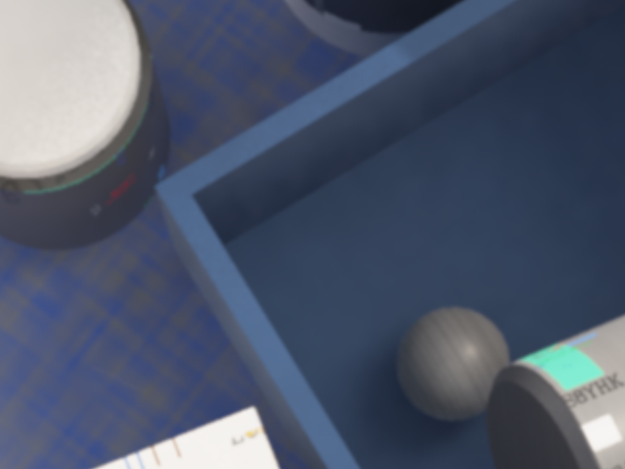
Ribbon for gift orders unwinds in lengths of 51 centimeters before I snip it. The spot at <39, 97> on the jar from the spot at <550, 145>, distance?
about 22 centimeters
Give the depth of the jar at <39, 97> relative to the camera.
about 132 centimeters
